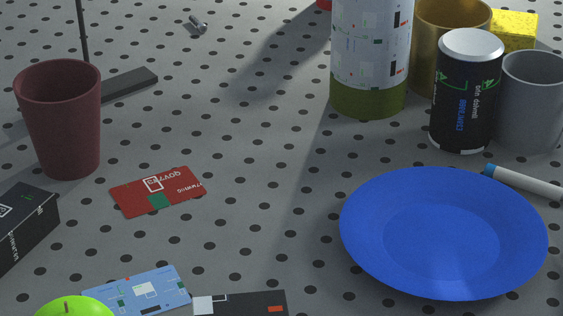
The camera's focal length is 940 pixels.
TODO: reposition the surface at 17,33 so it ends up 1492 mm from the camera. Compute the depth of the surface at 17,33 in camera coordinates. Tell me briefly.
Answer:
Roughly 1213 mm.
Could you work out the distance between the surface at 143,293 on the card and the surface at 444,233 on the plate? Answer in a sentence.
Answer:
It's about 286 mm.
